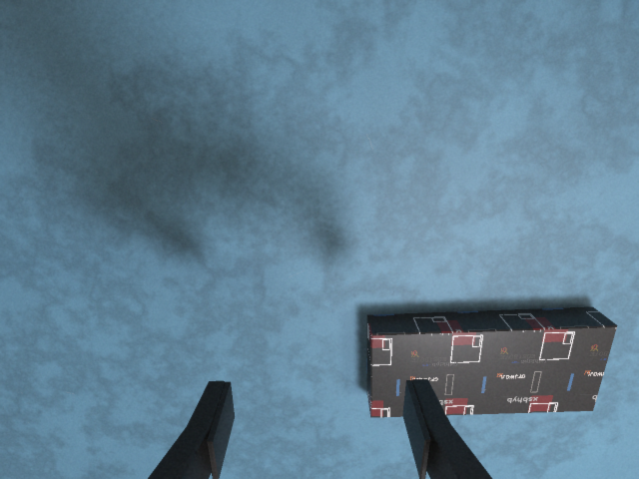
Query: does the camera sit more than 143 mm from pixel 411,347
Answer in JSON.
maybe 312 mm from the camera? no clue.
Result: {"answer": true}
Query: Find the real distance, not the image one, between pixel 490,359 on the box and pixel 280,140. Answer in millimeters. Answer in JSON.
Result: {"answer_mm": 184}
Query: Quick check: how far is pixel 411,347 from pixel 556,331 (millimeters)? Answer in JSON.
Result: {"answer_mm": 86}
